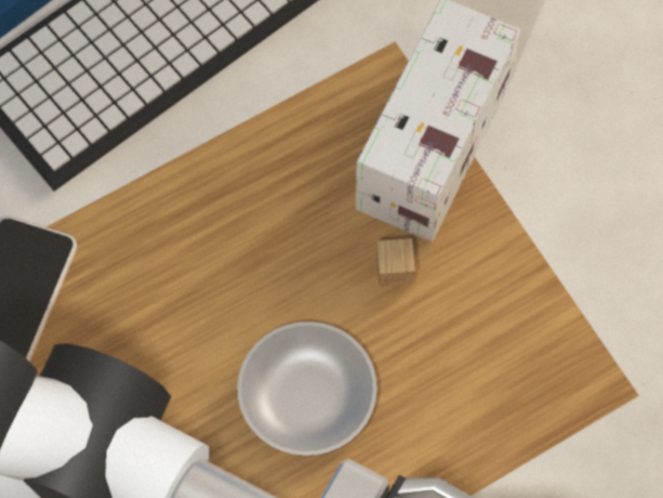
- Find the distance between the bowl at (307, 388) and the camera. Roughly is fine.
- Around 138 cm
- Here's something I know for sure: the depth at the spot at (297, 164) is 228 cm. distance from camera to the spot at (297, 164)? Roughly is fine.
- 228 cm
